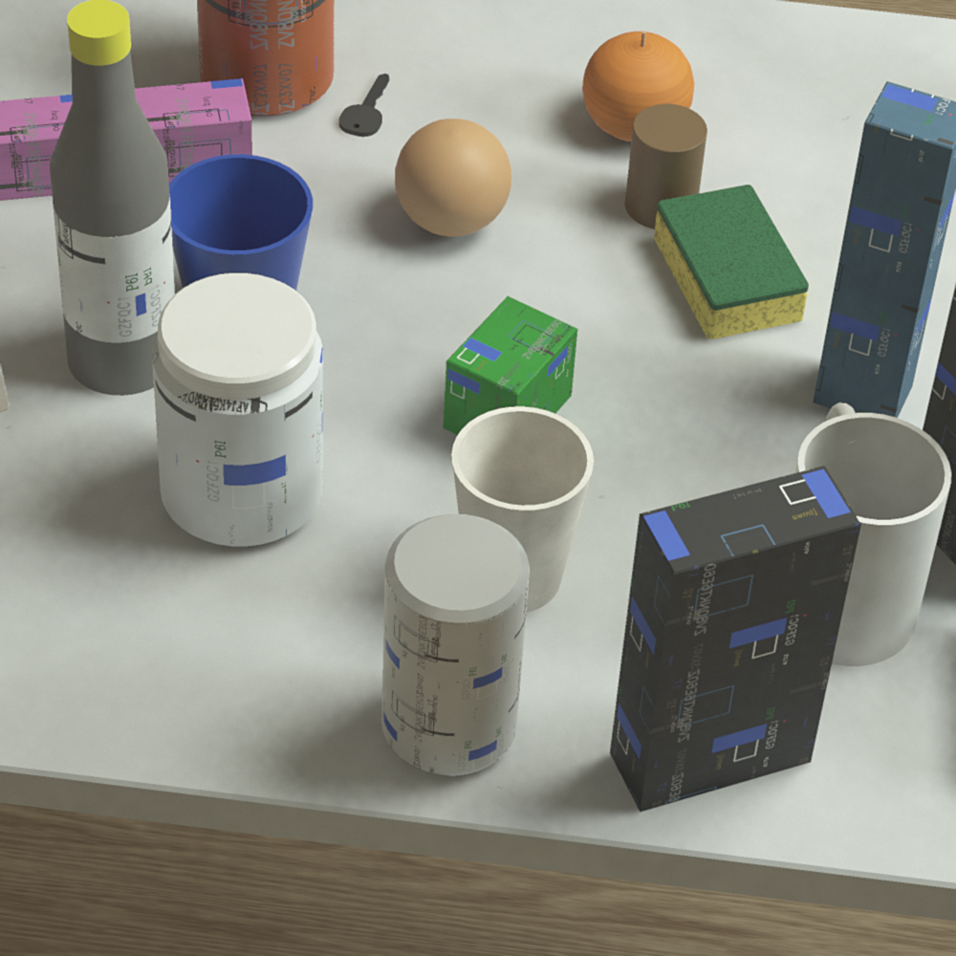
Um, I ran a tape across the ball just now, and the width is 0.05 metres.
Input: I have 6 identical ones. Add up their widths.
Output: 0.3 metres
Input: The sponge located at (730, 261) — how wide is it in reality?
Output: 0.05 metres
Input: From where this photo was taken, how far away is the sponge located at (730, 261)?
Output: 1.2 metres
